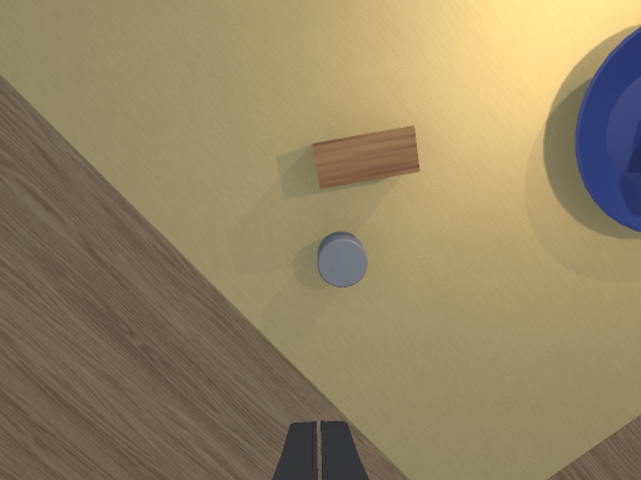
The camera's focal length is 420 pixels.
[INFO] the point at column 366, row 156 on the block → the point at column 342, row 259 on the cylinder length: 8cm
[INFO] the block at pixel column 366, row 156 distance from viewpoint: 29.7cm
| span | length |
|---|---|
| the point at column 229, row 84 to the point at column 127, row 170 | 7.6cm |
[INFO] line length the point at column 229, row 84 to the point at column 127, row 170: 7.6cm
